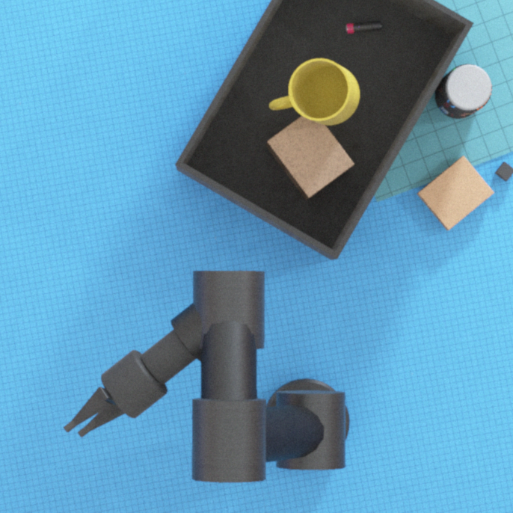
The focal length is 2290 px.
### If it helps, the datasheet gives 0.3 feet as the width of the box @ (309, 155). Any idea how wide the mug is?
0.4 feet

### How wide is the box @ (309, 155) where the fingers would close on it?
0.3 feet

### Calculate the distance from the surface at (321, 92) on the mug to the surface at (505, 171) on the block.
1.1 feet

